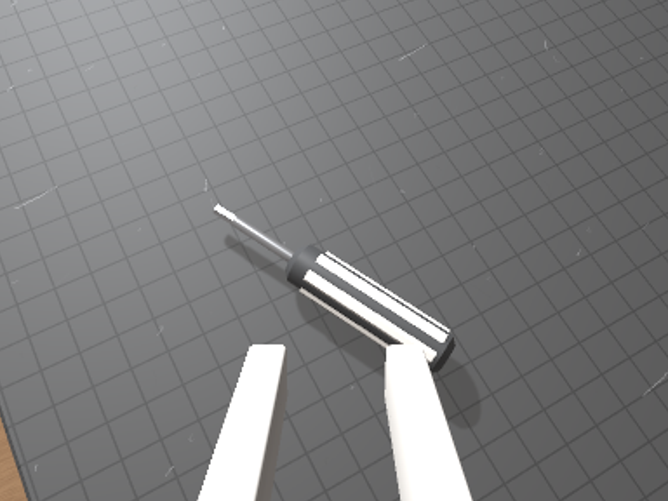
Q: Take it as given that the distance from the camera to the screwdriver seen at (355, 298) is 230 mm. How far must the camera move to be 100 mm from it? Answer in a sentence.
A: That comes to 130 mm.
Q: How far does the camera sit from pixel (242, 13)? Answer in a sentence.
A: Relative to the camera, pixel (242, 13) sits at a depth of 314 mm.
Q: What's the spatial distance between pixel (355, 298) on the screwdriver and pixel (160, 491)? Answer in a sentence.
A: As the crow flies, pixel (355, 298) on the screwdriver to pixel (160, 491) is 101 mm.
